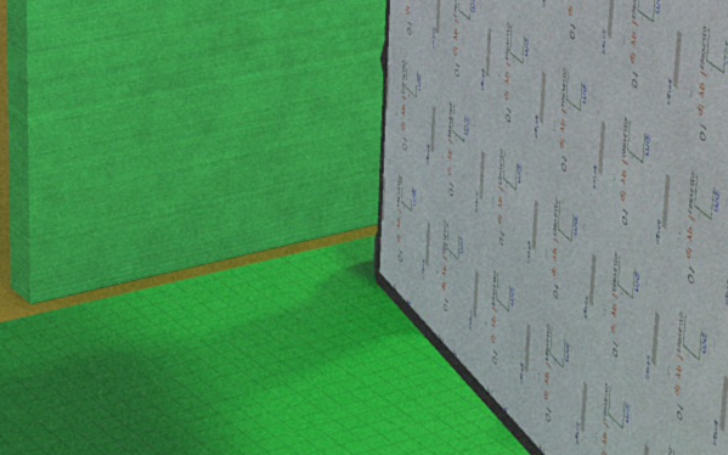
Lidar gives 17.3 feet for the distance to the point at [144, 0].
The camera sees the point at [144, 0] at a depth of 17.3 feet.
